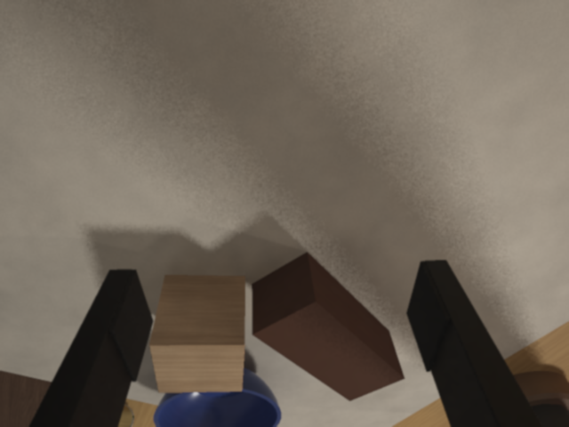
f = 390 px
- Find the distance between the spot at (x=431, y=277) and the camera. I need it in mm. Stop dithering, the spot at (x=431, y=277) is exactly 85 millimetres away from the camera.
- 85 millimetres
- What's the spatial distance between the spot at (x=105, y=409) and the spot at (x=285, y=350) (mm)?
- 128 millimetres
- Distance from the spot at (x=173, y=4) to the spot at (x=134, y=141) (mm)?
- 53 millimetres
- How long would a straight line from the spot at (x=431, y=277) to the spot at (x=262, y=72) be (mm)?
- 92 millimetres
